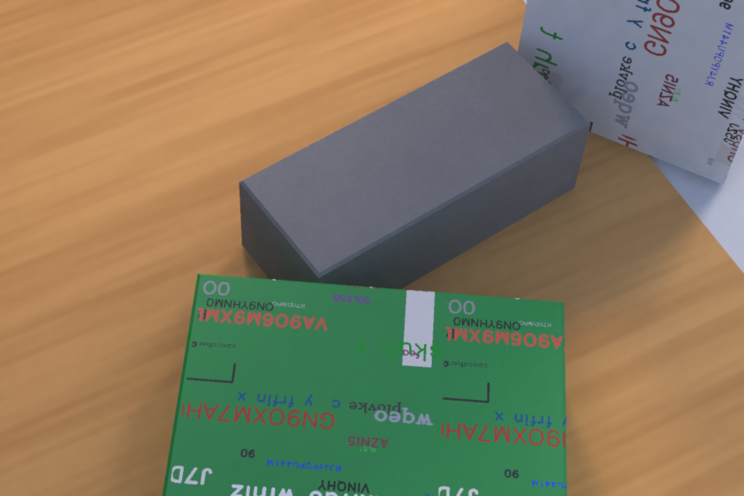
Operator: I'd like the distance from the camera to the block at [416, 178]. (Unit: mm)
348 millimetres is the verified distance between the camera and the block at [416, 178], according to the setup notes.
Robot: 348
